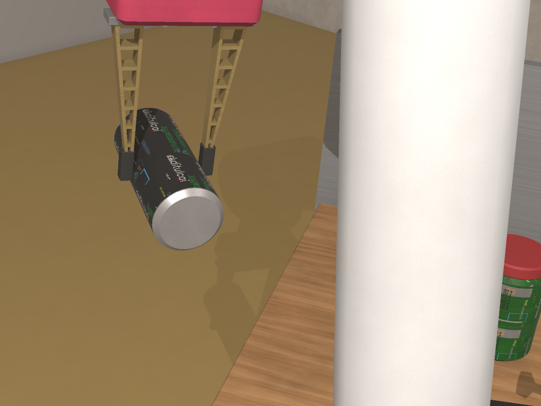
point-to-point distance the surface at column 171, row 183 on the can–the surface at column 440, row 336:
26.3 cm.
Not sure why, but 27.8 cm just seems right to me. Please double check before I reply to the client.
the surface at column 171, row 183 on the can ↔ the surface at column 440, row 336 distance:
26.3 cm.
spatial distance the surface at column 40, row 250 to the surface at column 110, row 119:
91.6 cm.
